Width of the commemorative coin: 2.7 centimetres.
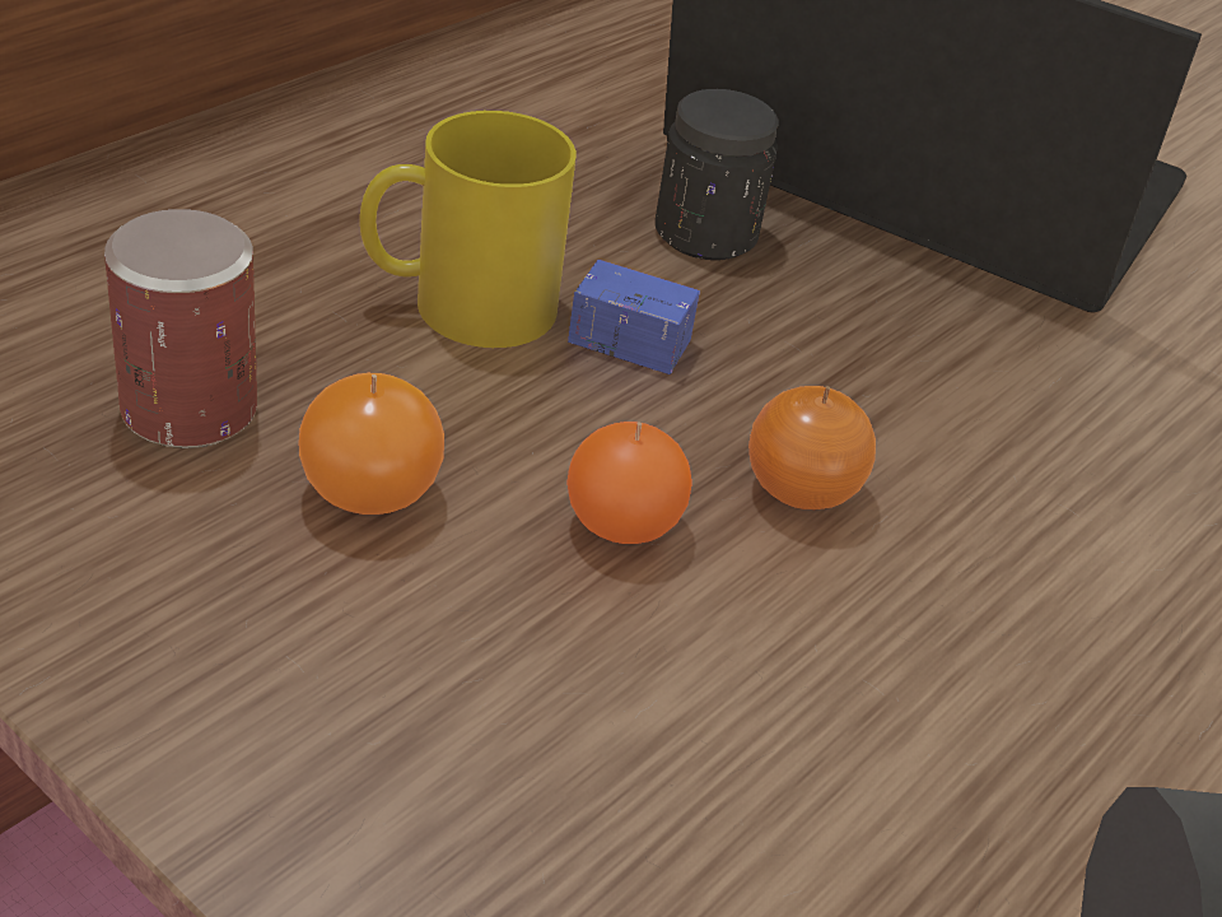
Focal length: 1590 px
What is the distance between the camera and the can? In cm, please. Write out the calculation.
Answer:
True size ≈ 7.2 cm
Opposite edges: (112, 331), (255, 325)
Size in the image = √((255 − 112)² + (331 − 325)²) = 143 px
Distance = focal length × true size ÷ size in the image = 1590 × 7.2 ÷ 143 = 80.1 cm
